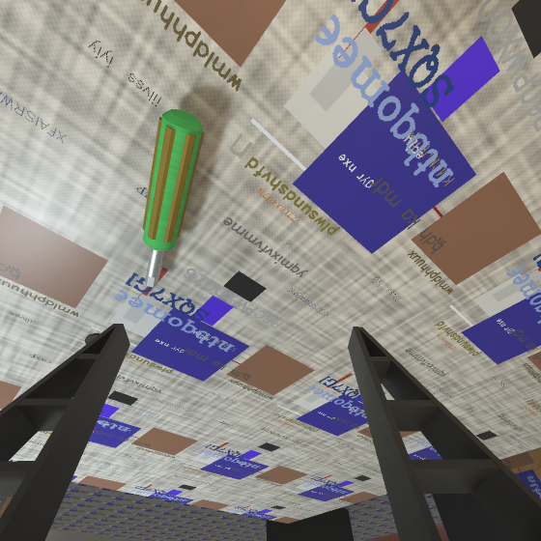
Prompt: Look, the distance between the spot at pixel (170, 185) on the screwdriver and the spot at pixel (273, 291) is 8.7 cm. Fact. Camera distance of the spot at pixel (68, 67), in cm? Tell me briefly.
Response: That's 10.8 cm.

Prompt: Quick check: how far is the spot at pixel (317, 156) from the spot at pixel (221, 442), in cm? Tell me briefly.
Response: Straight line: 30.4 cm.

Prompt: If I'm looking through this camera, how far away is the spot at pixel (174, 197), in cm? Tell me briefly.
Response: The camera is 12.4 cm from the spot at pixel (174, 197).

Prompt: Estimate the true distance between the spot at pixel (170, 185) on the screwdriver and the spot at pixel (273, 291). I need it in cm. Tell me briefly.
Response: I get 8.7 cm.

